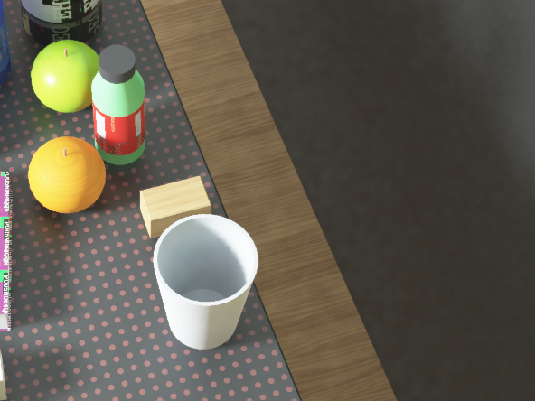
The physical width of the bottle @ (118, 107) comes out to 4 centimetres.
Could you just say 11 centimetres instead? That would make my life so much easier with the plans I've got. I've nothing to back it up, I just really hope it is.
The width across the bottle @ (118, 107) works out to 4 centimetres.
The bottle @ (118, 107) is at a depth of 128 centimetres.
